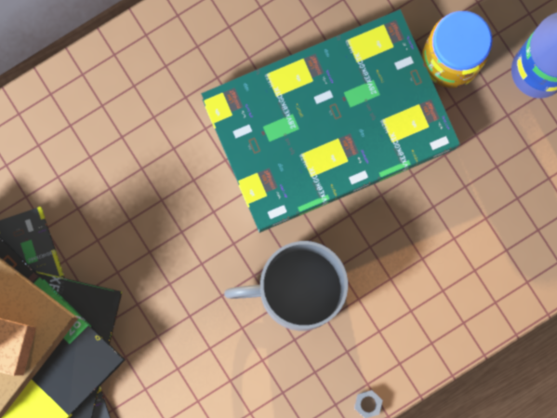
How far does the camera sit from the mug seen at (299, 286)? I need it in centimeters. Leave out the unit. 161
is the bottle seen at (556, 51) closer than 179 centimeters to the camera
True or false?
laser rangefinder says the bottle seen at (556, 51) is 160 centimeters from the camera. True
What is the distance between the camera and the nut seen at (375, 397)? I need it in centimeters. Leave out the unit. 172
